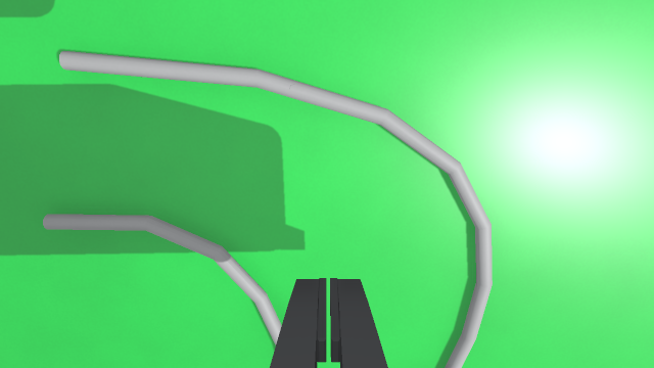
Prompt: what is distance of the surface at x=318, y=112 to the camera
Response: 4.4 inches, roughly.

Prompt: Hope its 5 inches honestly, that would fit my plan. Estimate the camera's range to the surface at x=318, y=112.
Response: I'd estimate 4.4 inches.

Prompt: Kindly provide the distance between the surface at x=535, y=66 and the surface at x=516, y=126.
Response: They're about 0.7 inches apart.

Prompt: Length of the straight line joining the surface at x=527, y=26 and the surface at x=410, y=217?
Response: They're about 2.6 inches apart.

